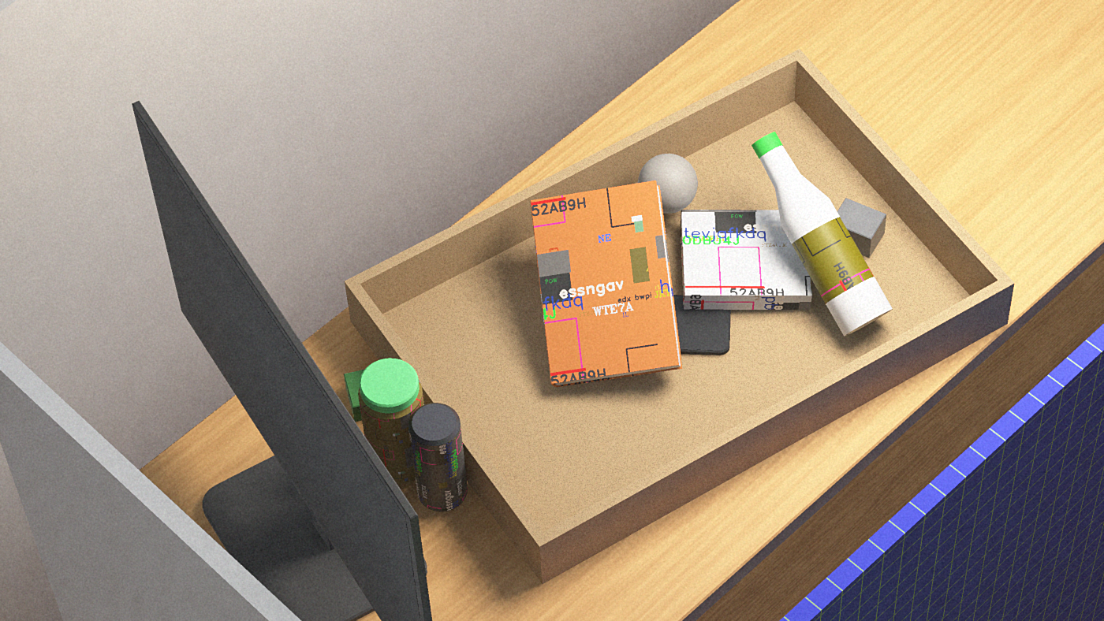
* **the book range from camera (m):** 3
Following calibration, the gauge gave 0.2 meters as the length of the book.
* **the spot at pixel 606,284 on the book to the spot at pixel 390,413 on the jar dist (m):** 0.3
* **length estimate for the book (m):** 0.2
